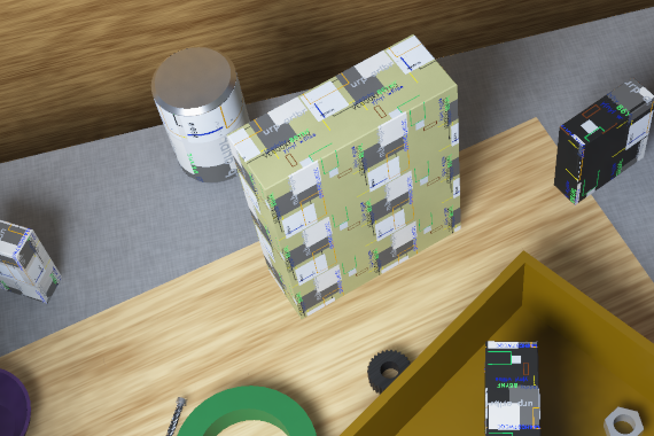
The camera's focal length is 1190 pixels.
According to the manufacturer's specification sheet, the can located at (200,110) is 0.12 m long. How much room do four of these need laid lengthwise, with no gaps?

0.48 m

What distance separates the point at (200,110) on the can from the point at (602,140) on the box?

Approximately 0.319 m

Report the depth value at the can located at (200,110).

Approximately 0.961 m

